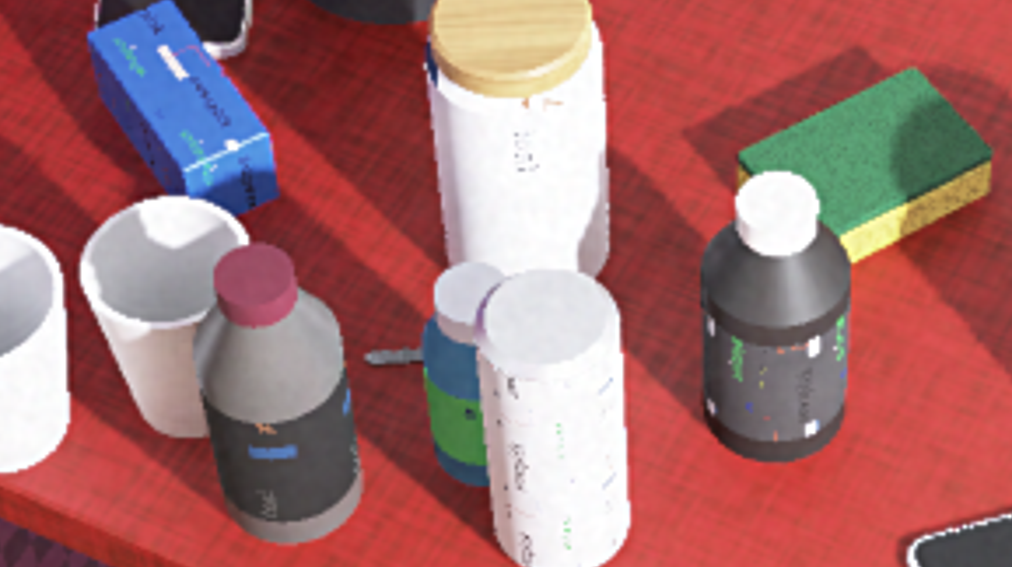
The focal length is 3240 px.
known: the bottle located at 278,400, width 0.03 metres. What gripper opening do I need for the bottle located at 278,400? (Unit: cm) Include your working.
True size ≈ 3.0 cm, as given
There's nothing to calculate: the width is 3.0 cm.
